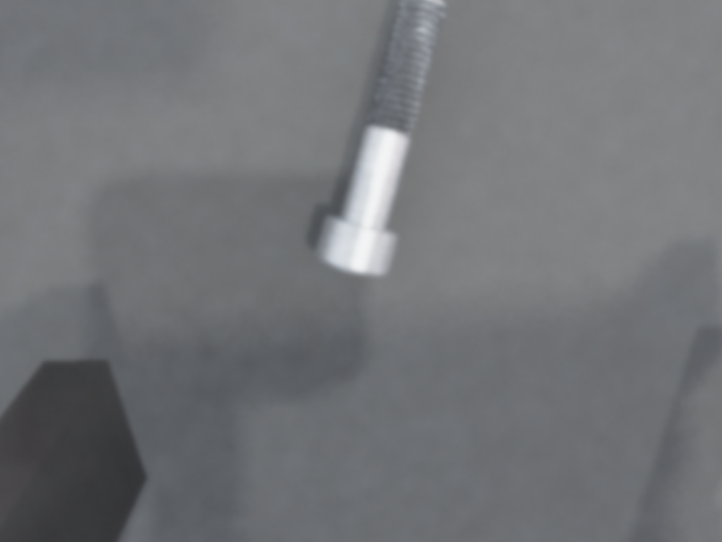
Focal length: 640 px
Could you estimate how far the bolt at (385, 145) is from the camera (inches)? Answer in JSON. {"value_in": 4}
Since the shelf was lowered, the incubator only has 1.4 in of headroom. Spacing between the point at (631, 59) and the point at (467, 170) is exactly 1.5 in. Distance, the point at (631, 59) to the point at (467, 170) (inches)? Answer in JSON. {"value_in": 1.5}
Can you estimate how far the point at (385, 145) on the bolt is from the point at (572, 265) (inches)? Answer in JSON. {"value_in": 1.7}
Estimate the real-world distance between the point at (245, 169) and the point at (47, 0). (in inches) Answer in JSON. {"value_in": 1.6}
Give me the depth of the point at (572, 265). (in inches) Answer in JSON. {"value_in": 4.7}
